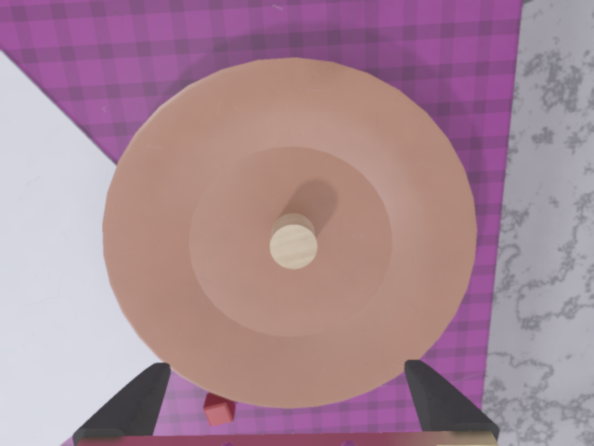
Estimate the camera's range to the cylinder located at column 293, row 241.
262 mm.
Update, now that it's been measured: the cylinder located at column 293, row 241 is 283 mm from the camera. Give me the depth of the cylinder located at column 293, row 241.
283 mm.
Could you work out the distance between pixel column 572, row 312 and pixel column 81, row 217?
1285 mm.
